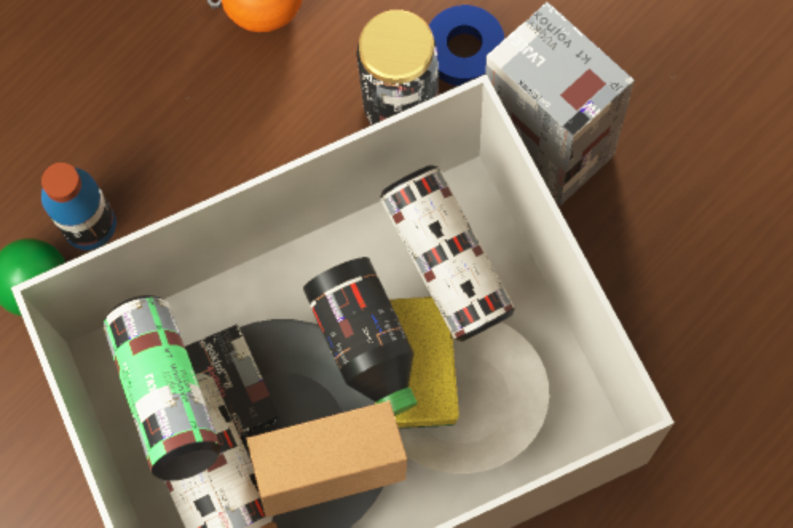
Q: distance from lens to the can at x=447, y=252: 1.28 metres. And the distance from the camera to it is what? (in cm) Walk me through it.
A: Distance from the camera = 128.0 cm (as stated)
No estimate is needed, so the answer is 128.0 cm.
